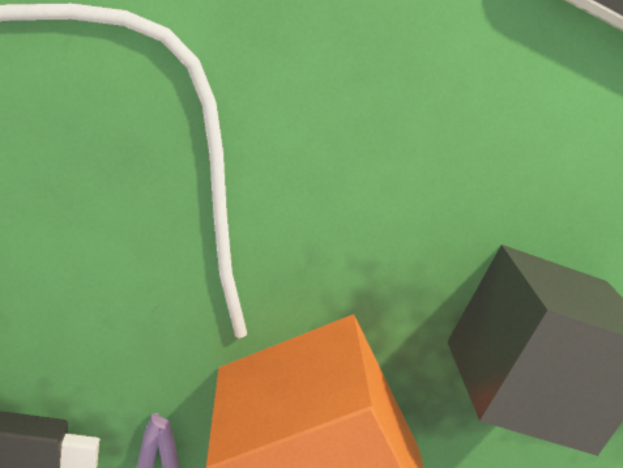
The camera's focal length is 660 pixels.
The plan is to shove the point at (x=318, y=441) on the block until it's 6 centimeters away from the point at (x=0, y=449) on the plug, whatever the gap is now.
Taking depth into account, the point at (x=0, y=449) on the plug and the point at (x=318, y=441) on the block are 9 centimeters apart.
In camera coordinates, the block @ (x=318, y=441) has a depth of 15 centimeters.
